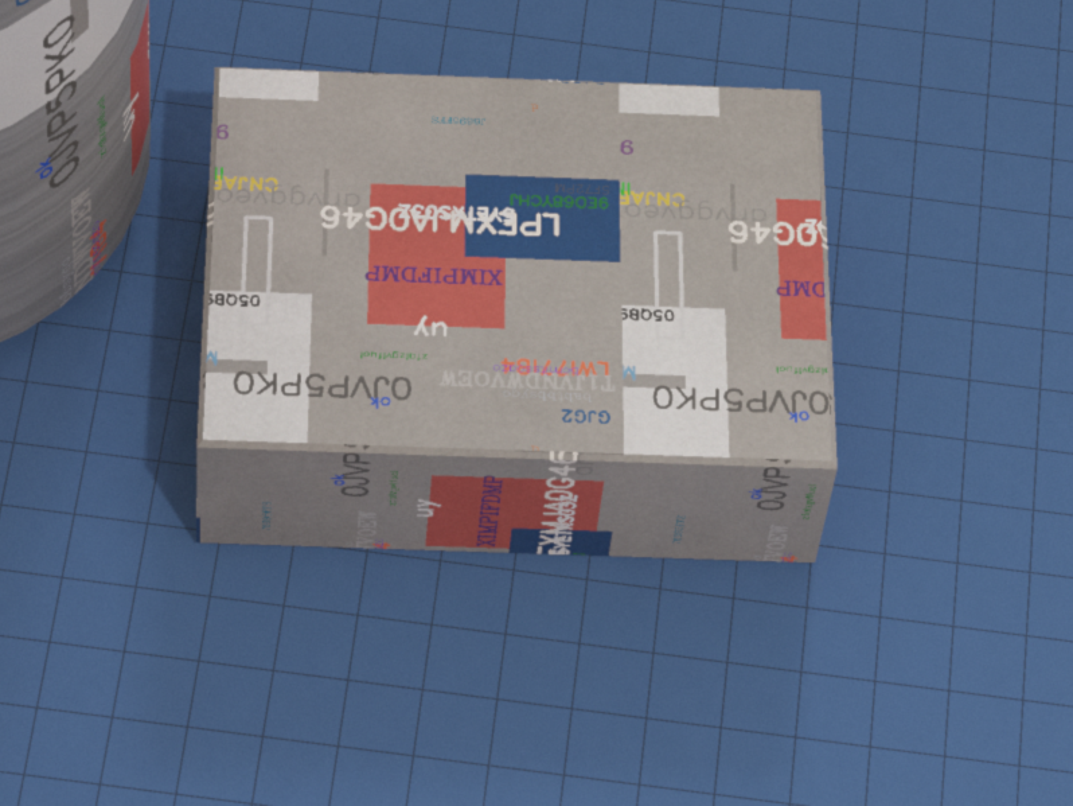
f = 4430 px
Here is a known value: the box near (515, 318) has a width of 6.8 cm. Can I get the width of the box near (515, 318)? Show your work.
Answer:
Actual size = 6.8 cm (from the question)
So the width is 6.8 cm.
